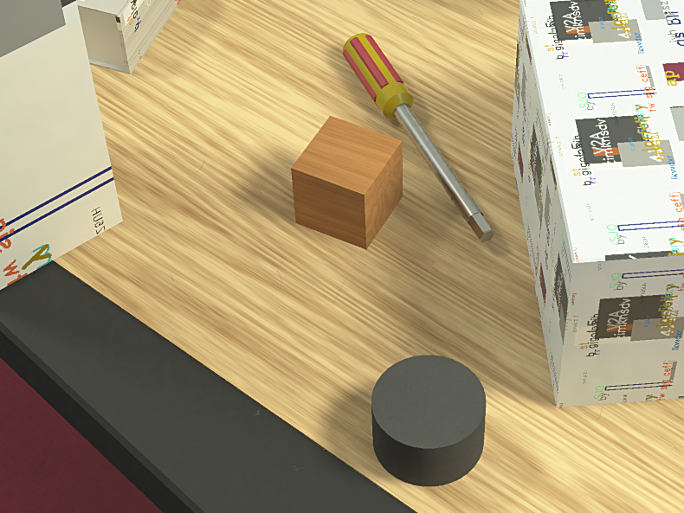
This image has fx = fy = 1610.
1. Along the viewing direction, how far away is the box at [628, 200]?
53 centimetres
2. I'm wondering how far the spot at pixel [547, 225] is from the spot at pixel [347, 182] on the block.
8.4 centimetres
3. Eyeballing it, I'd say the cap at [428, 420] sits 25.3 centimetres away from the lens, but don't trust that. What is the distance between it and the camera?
54.5 centimetres
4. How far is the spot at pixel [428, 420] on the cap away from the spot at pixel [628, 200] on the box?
10 centimetres
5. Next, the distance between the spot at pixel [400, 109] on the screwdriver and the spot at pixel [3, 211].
16.9 centimetres
